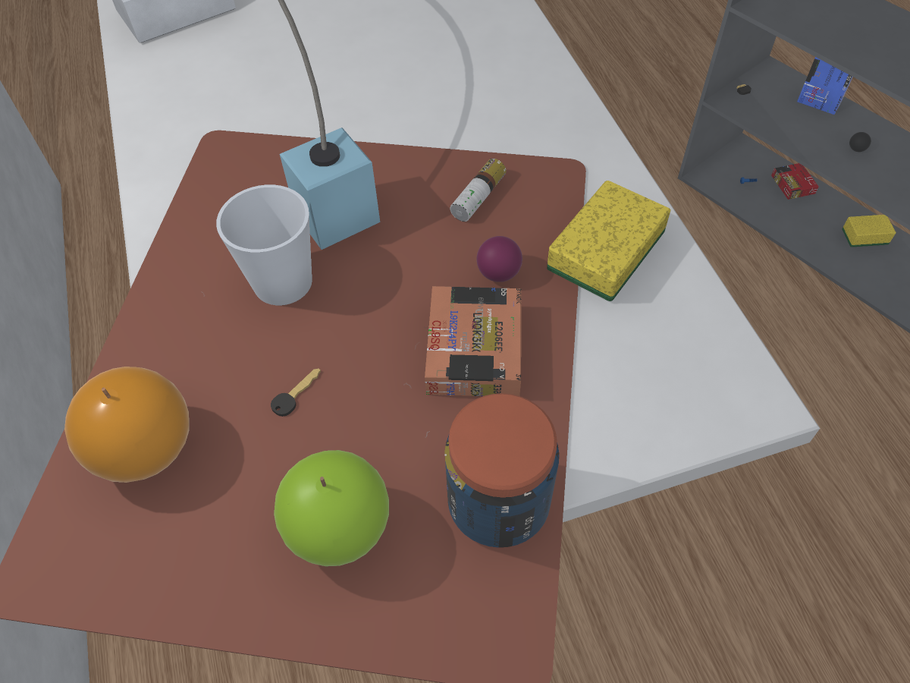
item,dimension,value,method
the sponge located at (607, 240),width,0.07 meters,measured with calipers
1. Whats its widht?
0.07 meters
